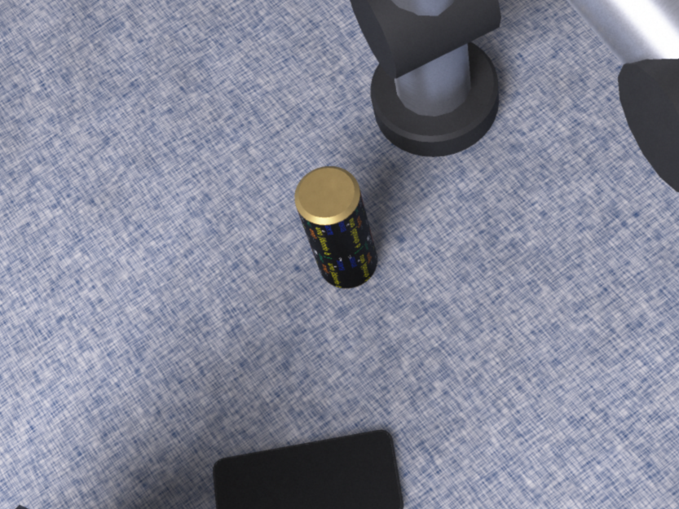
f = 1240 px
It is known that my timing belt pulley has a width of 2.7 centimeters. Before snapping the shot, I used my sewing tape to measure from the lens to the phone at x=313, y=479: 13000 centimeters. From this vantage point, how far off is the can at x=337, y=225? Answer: Around 98.6 centimeters
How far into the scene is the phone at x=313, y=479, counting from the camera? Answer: That 13000 centimeters doesn't fit this picture. I'd estimate 102 centimeters.
